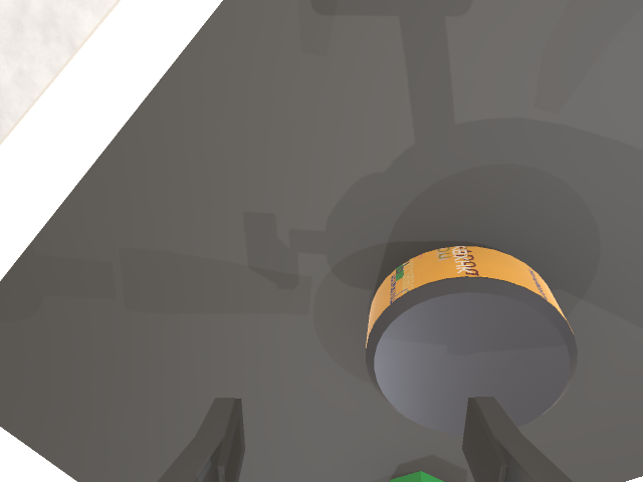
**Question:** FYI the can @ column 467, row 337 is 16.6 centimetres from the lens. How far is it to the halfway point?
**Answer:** Going by the figure you gave, it's 8.3 centimetres.

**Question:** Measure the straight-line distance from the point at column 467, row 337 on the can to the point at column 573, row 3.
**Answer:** 12.1 centimetres

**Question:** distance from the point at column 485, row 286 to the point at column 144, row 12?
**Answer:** I get 16.6 centimetres.

